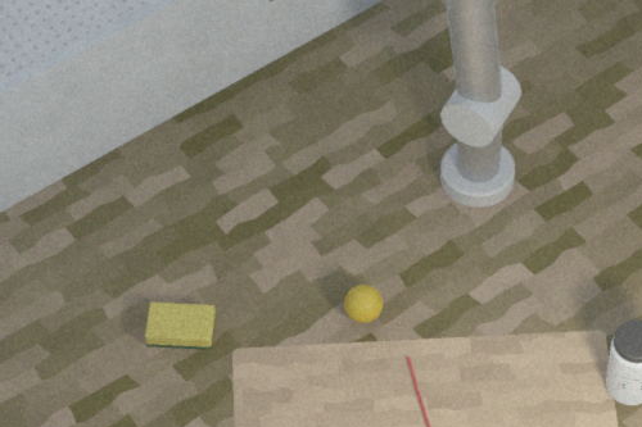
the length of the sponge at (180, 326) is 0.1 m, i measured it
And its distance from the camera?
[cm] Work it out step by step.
True span ≈ 10.0 cm (from the question)
Edges: (147, 324), (214, 327)
Apparent span = √((214 − 147)² + (327 − 324)²) = 67 px
Focal length ≈ 2320 px
Distance = focal length × true span / apparent span = 2320 × 10.0 / 67 = 346.3 cm
